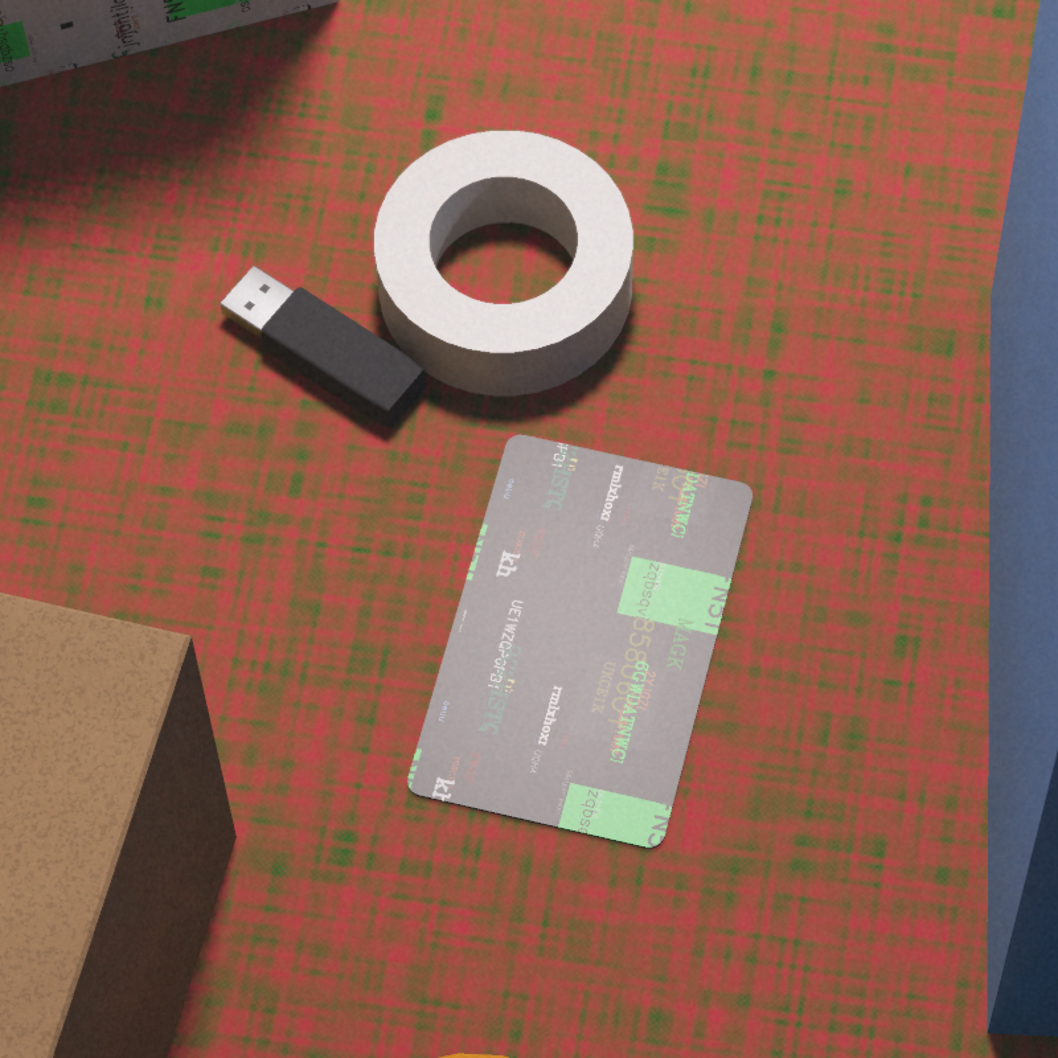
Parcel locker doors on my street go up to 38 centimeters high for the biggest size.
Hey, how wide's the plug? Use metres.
0.016 m
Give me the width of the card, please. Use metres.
0.054 m
